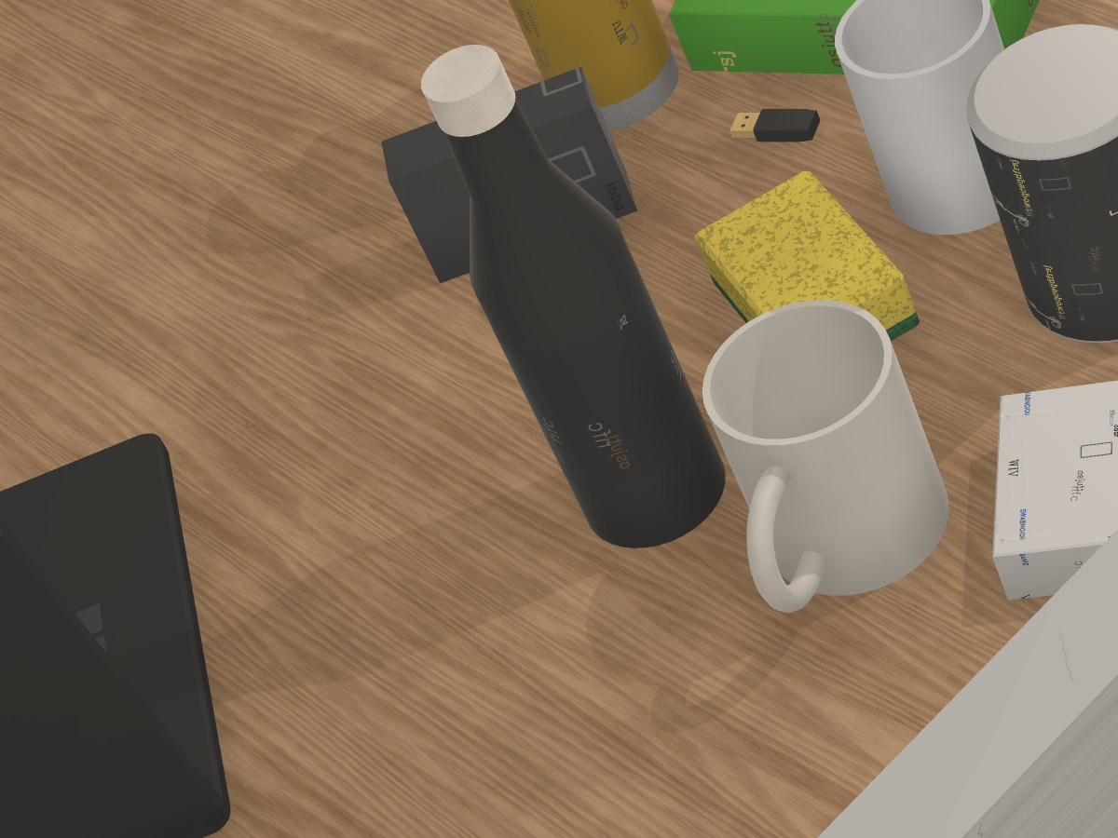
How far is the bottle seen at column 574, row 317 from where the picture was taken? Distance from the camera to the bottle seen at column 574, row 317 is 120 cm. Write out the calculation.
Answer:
Distance from the camera: about 120.0 cm (your figure)
No estimate is needed, so the answer is 120.0 cm.
